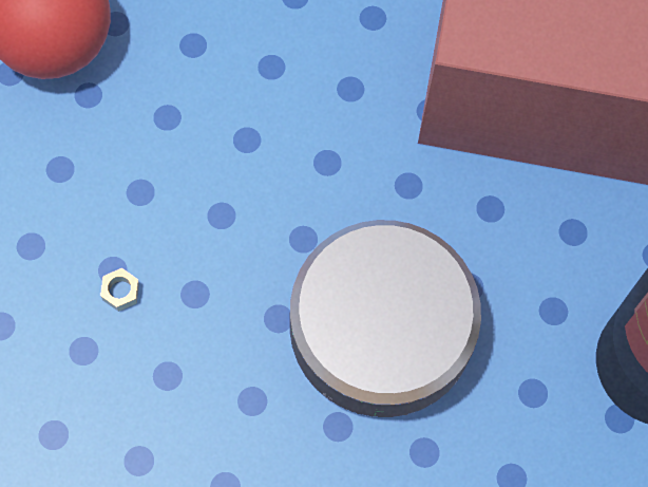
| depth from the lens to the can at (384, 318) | 67.9 cm |
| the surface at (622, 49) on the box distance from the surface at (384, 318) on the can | 15.6 cm |
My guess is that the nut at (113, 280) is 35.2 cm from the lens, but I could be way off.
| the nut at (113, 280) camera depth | 71.2 cm |
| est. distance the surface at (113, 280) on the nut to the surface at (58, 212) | 4.5 cm |
